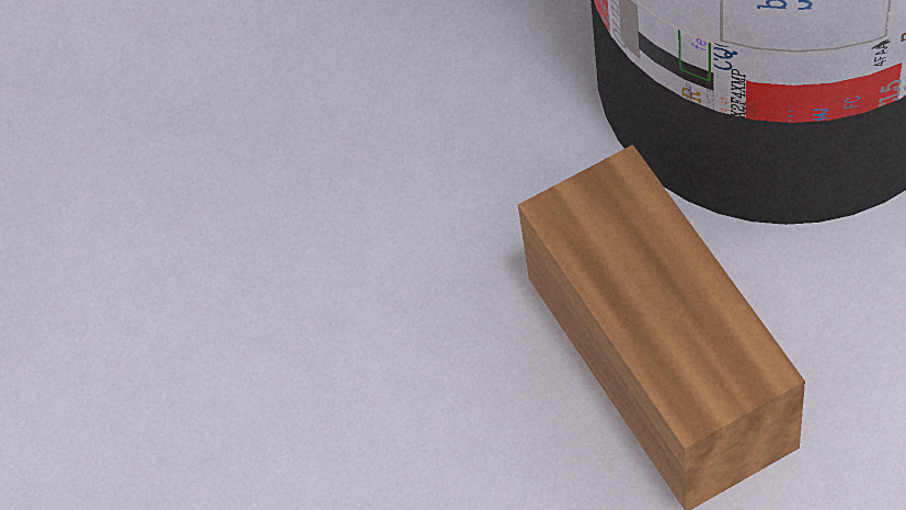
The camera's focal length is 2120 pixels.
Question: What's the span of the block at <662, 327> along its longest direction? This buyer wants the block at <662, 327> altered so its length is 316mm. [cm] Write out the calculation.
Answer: Distance from the camera ≈ 44.1 cm
Endpoints: (565, 179), (761, 470)
Size in pixels = sqrt((761 - 565)^2 + (470 - 179)^2) = 351 px
True size = distance from the camera * size in pixels / focal length = 44.1 * 351 / 2120 = 7.3 cm
